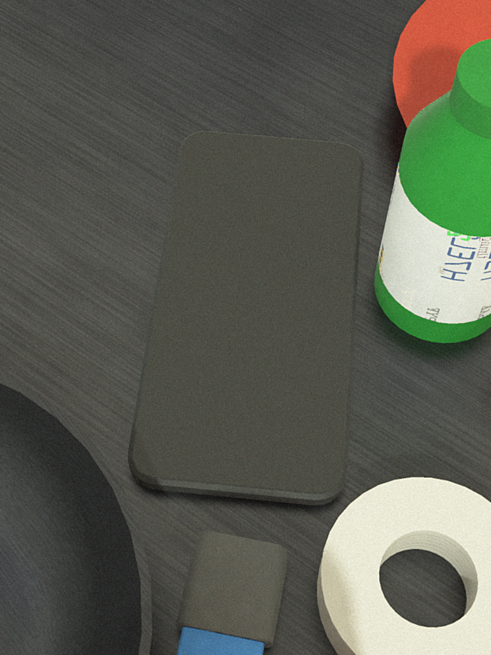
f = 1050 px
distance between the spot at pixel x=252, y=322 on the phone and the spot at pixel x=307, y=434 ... 50 millimeters.
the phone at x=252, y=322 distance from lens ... 400 millimeters.
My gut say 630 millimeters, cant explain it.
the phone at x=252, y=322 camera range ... 400 millimeters.
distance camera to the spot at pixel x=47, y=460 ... 345 millimeters.
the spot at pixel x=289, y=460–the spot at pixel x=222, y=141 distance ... 147 millimeters.
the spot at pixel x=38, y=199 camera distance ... 438 millimeters.
